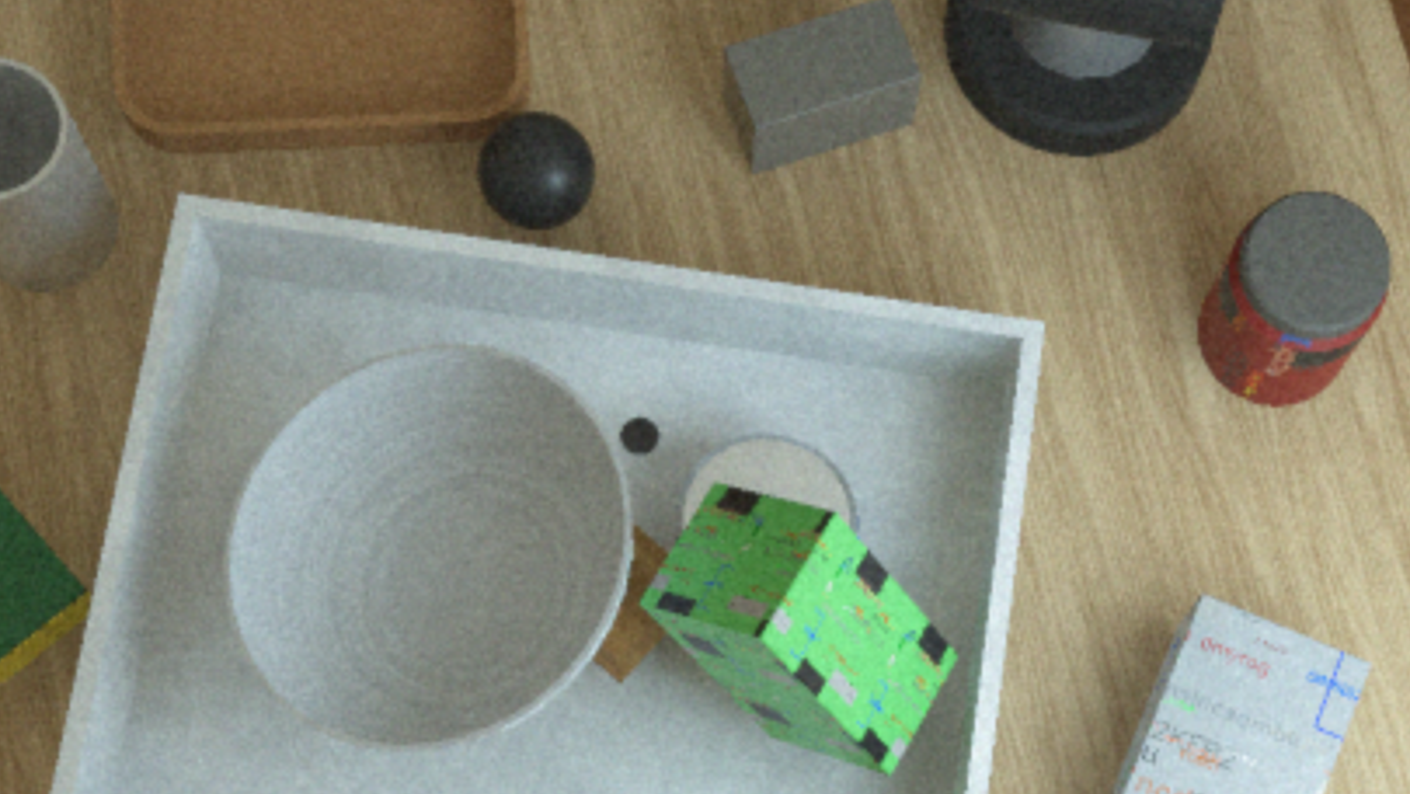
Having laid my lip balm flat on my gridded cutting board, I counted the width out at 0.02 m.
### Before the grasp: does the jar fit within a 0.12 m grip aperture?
Yes

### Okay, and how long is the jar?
0.11 m

